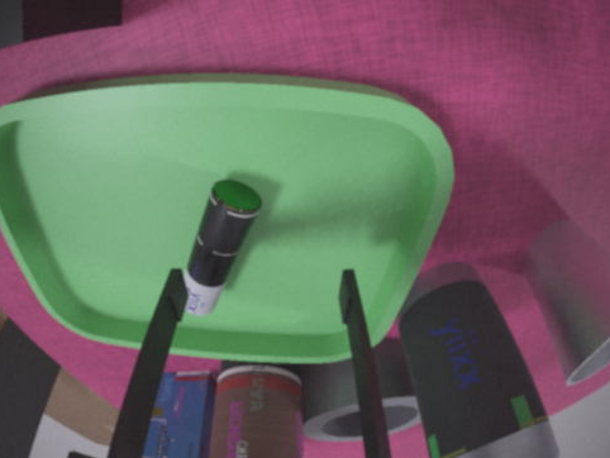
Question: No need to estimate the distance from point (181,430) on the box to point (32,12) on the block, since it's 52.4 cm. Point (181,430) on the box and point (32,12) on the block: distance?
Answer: 52.4 cm

